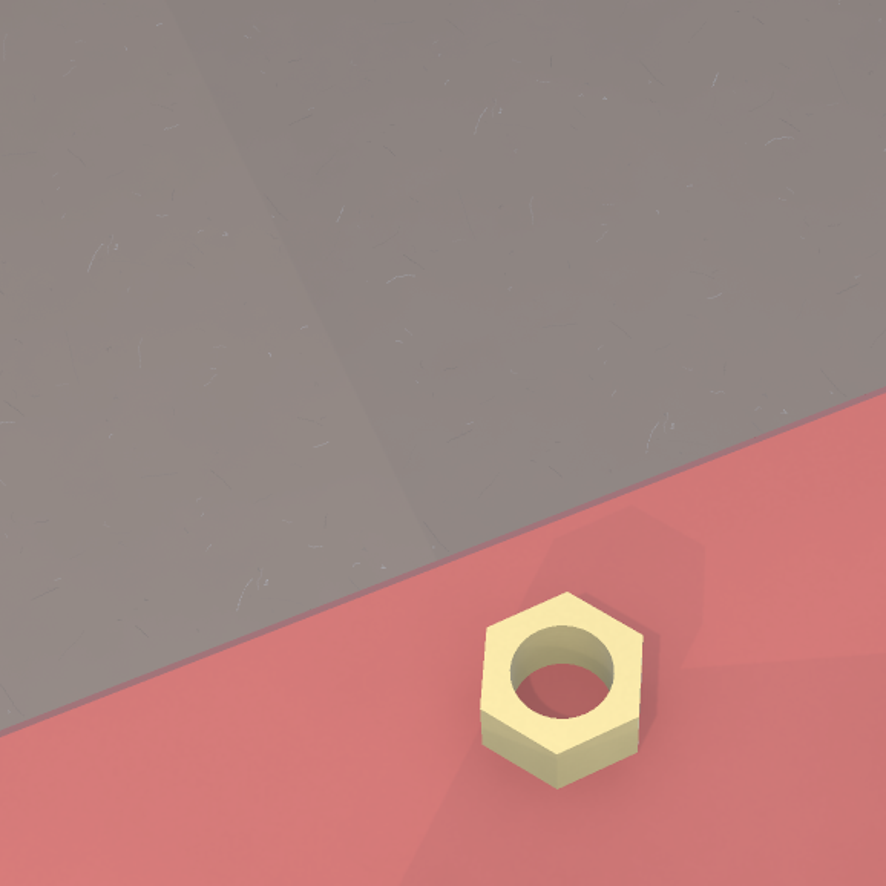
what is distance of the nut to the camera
375 mm
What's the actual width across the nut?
19 mm
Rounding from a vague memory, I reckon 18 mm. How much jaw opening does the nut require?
19 mm
